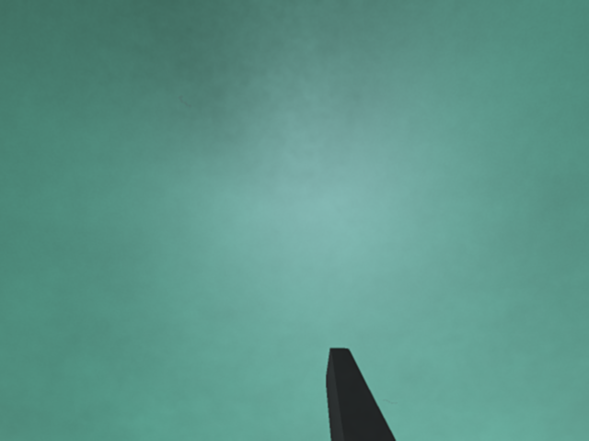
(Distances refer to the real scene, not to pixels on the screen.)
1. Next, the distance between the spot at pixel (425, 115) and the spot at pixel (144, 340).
15 centimetres
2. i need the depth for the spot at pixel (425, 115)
17.4 centimetres
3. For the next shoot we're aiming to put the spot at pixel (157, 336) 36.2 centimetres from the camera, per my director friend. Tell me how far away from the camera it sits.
22.6 centimetres
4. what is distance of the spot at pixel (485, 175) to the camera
19 centimetres
